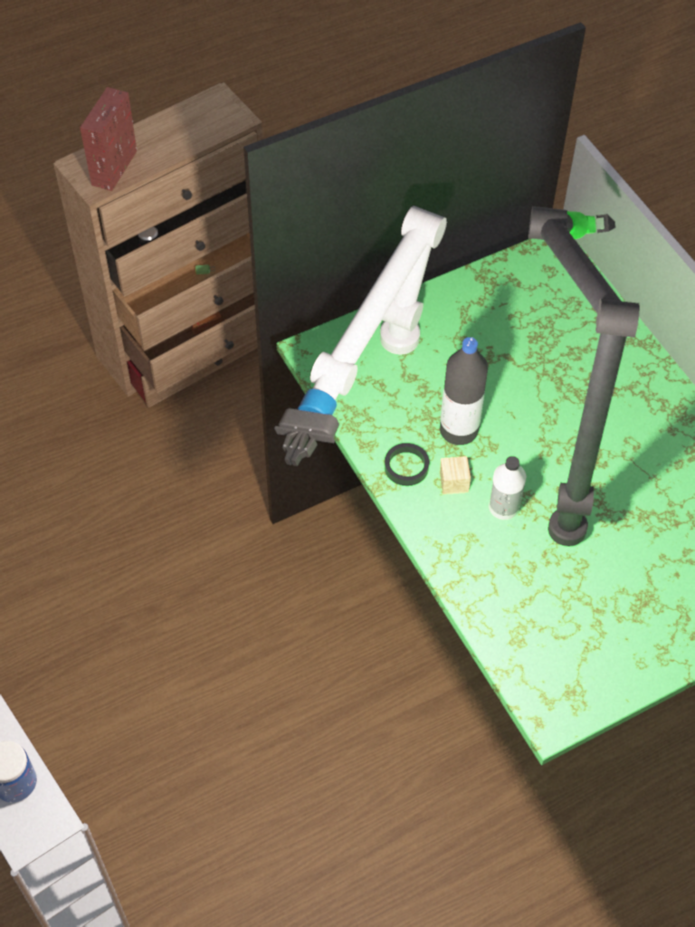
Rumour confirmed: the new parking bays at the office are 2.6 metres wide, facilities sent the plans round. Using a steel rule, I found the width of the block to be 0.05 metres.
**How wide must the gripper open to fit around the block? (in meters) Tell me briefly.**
0.05 metres wide.

